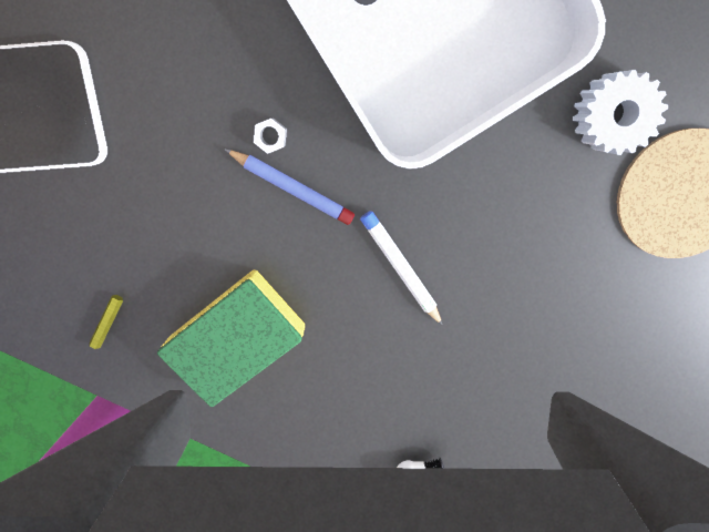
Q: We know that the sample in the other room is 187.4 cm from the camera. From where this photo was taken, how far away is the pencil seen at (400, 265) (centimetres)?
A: 36.1 cm
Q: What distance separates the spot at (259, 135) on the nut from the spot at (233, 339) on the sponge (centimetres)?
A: 14.1 cm
